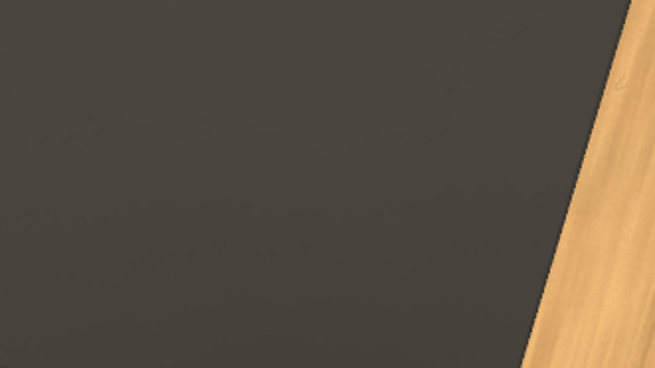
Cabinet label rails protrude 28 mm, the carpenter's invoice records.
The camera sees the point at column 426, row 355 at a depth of 86 mm.
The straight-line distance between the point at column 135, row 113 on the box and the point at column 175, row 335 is 23 mm.
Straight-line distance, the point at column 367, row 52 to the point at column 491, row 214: 20 mm.
